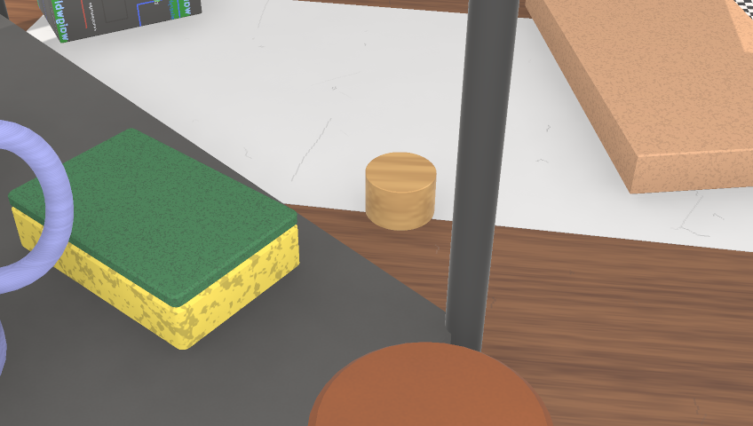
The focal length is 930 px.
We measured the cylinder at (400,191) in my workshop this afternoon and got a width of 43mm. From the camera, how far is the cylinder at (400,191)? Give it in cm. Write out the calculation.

Physical span: about 4.3 cm (from the question)
Edges: (365, 191), (435, 191)
Apparent span = 435 - 365 = 70 px
Distance from the camera = focal length * physical span / apparent span = 930 * 4.3 / 70 = 57.1 cm
